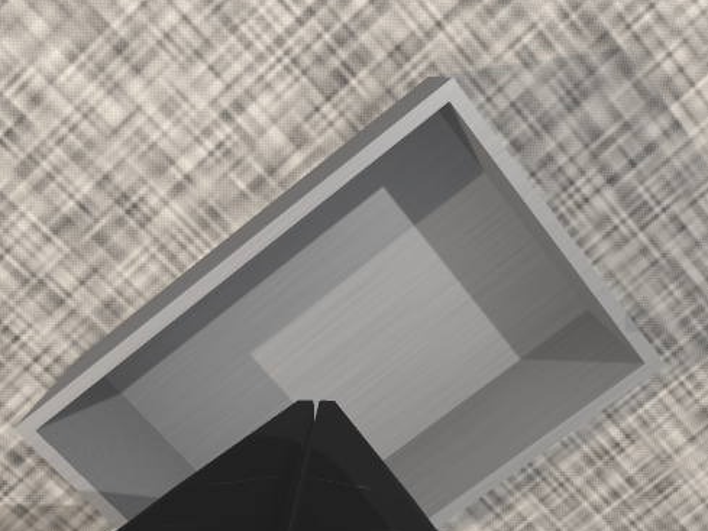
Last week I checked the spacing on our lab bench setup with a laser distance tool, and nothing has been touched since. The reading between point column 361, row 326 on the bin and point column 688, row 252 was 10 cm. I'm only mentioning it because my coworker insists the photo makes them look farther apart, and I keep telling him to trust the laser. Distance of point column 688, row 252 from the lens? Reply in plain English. The camera is separated from point column 688, row 252 by 21 cm.
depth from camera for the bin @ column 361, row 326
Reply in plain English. The distance from the camera to the bin @ column 361, row 326 is 21 cm.
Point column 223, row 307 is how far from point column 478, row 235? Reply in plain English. The direct distance between point column 478, row 235 and point column 223, row 307 works out to 8 cm.
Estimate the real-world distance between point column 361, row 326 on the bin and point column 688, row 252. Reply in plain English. A straight line from point column 361, row 326 on the bin to point column 688, row 252 would be 10 cm long.
